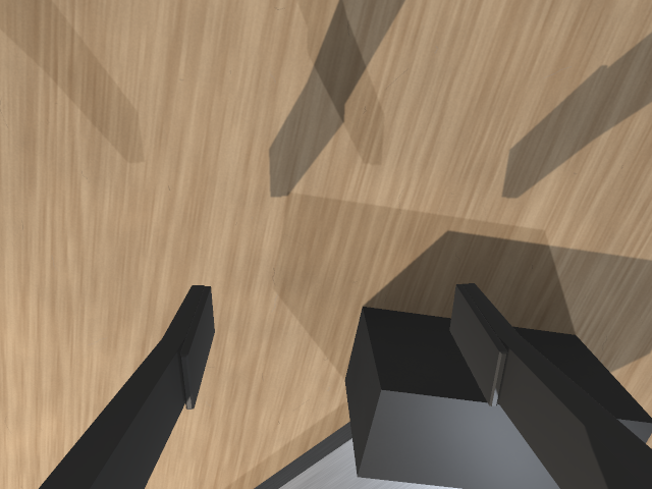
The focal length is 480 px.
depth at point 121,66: 16.5 cm
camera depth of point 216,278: 20 cm
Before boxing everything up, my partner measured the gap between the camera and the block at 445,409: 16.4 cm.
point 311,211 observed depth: 19 cm
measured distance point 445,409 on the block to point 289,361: 7.8 cm
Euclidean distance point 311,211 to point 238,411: 10.6 cm
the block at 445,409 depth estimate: 16.4 cm
